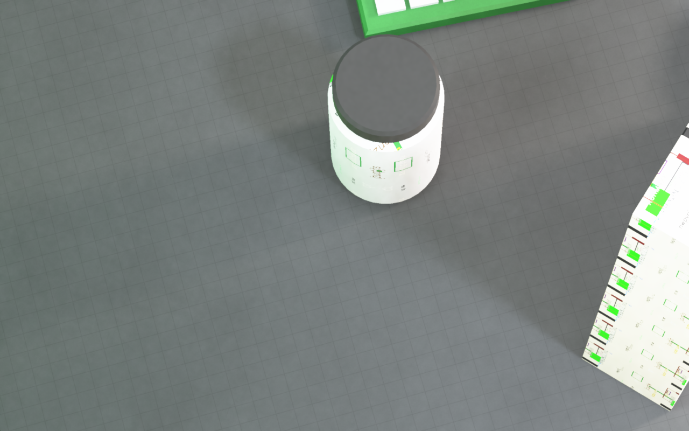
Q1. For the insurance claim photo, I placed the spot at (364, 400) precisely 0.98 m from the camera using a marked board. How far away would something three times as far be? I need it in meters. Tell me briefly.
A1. That would be 2.94 m.

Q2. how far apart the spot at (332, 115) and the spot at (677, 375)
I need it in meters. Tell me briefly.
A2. It comes to 0.17 m.

